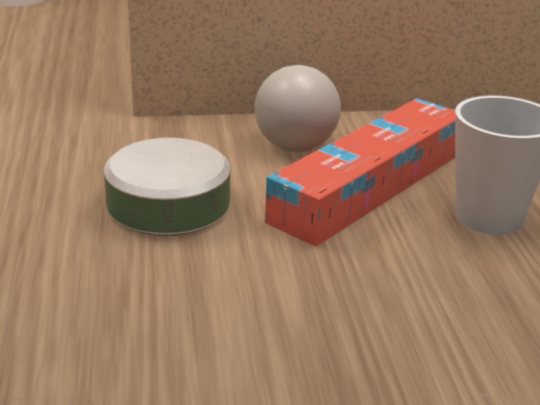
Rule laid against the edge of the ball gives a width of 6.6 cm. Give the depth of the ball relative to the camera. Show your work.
True size = 6.6 cm (from the question)
Edges: (254, 108), (340, 108)
Size in pixels = 340 − 254 = 86 px
Focal length ≈ 900 px
Depth = focal length × true size / size in pixels = 900 × 6.6 / 86 = 69.1 cm
